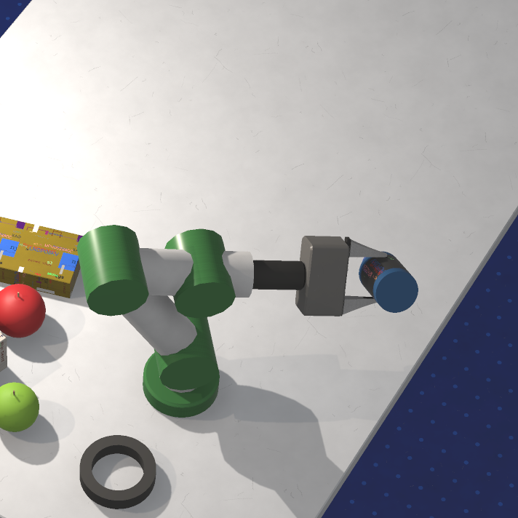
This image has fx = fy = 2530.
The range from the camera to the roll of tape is 3.6 metres.
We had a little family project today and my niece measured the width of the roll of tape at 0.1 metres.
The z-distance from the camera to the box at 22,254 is 3.5 metres.
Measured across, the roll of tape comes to 0.1 metres.
